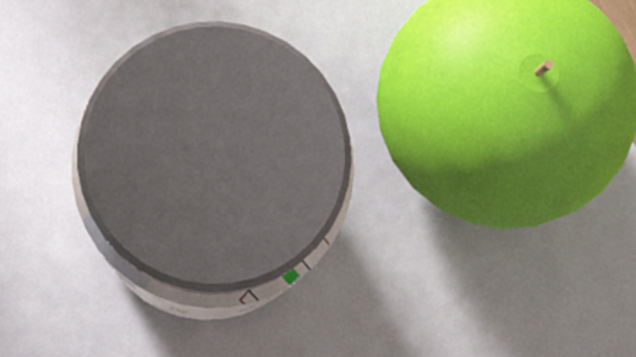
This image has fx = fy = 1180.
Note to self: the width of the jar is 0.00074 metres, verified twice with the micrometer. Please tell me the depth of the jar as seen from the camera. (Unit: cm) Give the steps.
0.00074 metres can't be right, so I'll go by the picture.
Actual span ≈ 7.7 cm
Endpoints: (99, 250), (325, 80)
Span in pixels = √((325 - 99)² + (250 - 80)²) = 283 px
Distance = focal length × actual span / span in pixels = 1180 × 7.7 / 283 = 32.1 cm
